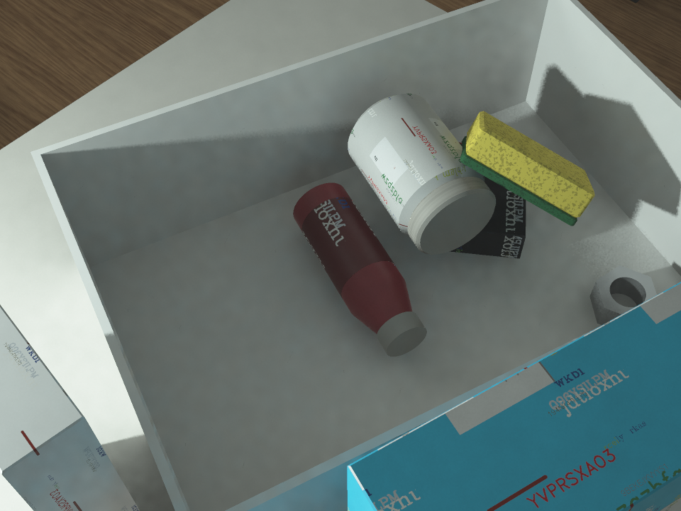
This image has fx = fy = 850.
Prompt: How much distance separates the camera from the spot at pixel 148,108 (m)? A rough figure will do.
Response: That's 0.71 m.

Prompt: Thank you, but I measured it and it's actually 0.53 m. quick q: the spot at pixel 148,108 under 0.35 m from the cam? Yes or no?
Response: no

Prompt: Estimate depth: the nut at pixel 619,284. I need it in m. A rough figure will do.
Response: 0.44 m.

